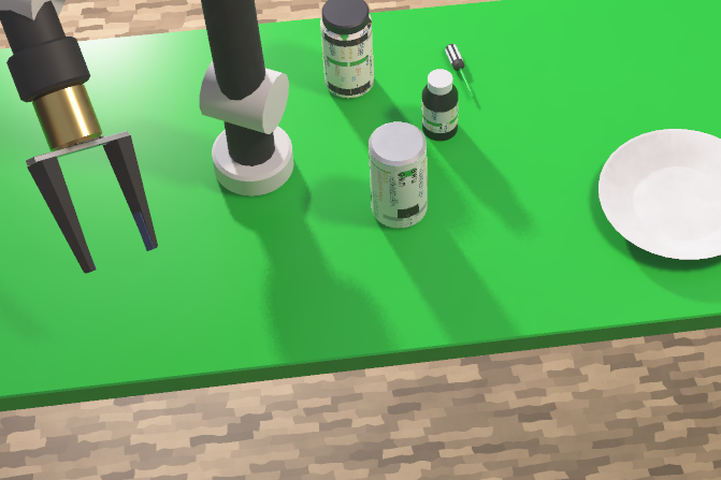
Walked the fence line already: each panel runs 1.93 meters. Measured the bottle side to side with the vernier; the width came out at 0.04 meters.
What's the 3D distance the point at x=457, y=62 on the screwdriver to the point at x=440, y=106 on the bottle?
0.12 meters.
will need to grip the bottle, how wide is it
0.04 meters.
